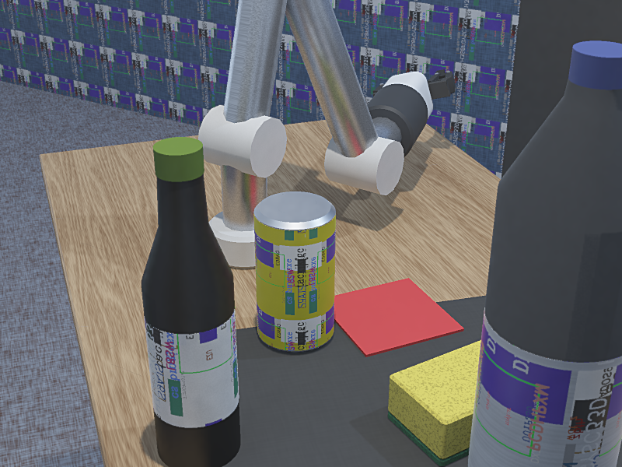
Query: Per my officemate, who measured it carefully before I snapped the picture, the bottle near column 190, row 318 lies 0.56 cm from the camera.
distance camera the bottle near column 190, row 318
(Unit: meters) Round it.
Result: I think there's been a mix-up: it looks like 0.56 m, not 0.56 cm.
